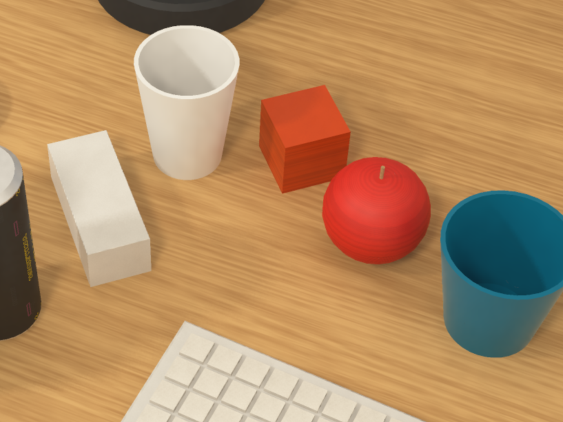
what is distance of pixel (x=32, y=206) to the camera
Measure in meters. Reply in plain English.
Its depth is about 0.944 meters.
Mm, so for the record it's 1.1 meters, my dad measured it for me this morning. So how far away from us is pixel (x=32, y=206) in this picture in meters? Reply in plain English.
It's 1.1 meters away.
